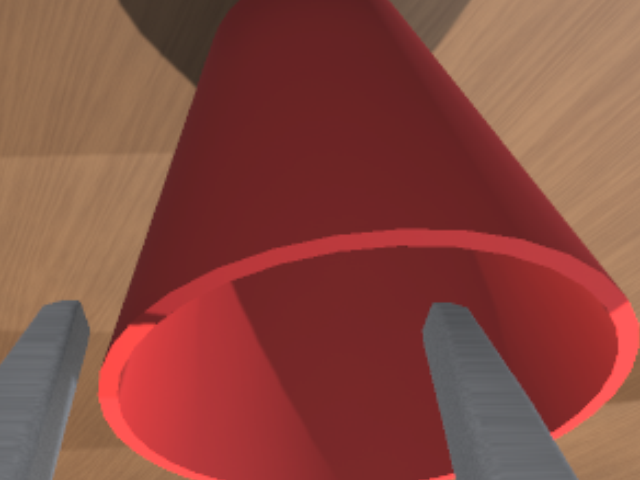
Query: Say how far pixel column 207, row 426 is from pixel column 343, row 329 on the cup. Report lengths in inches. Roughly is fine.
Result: 2 inches
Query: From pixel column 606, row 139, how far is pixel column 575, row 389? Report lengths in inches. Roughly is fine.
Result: 5 inches
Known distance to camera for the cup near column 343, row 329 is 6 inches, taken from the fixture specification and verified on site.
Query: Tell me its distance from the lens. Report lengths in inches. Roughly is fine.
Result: 6 inches
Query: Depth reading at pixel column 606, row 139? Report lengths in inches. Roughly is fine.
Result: 8 inches
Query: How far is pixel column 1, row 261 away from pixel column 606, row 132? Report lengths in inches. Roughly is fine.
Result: 9 inches
